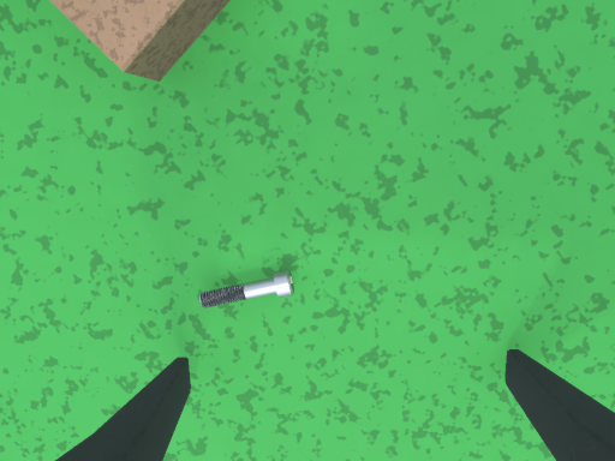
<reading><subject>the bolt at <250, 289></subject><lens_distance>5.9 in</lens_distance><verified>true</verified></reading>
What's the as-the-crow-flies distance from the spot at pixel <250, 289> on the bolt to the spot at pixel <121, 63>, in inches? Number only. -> 2.9
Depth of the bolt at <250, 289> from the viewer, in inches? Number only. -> 5.9
